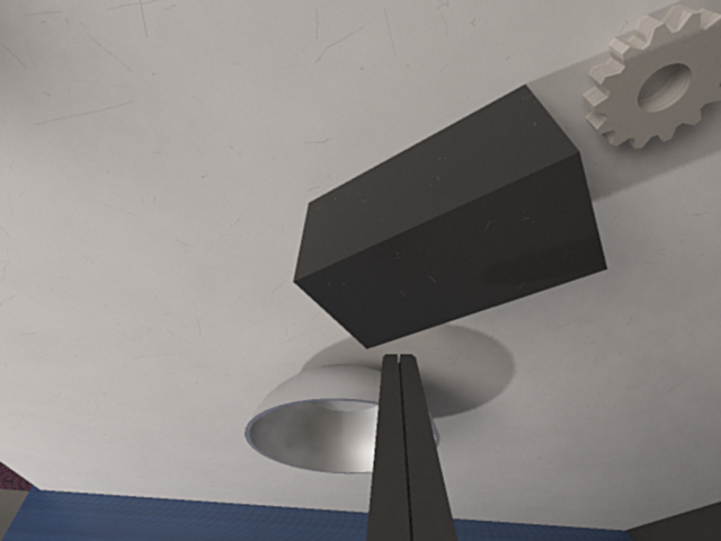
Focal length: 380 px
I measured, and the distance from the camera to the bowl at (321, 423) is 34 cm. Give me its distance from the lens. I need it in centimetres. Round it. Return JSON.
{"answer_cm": 34}

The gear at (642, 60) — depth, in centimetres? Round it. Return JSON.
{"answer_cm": 13}

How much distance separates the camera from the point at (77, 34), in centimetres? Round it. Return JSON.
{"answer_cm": 14}

